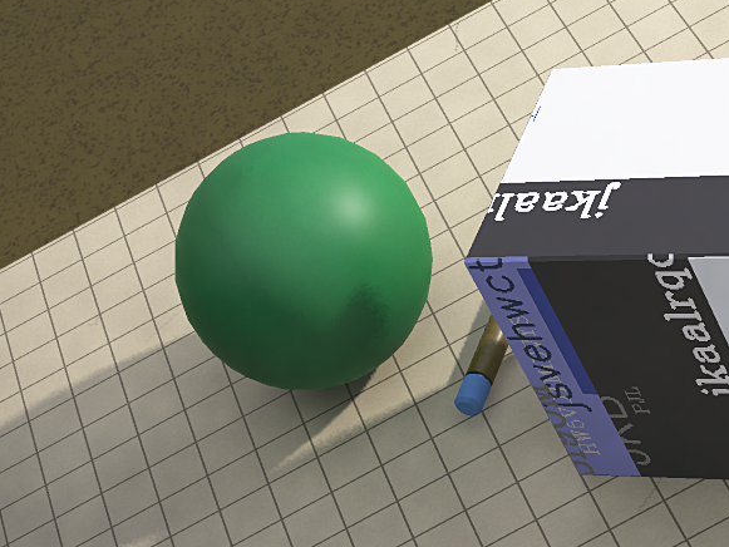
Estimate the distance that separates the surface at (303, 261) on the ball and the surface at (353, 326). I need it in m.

0.022 m

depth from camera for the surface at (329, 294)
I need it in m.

0.631 m

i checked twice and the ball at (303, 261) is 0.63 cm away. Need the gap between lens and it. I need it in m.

0.63 cm can't be right. It looks like about 0.63 m.

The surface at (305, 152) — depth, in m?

0.644 m

